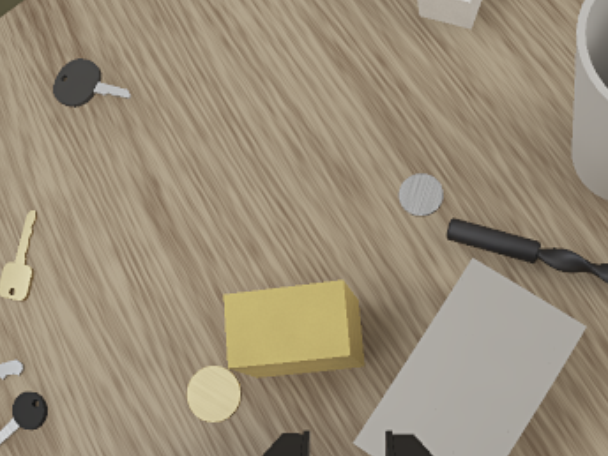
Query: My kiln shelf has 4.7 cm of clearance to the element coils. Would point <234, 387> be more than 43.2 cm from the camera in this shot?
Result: No
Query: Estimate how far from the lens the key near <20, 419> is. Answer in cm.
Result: Close to 35.5 cm.
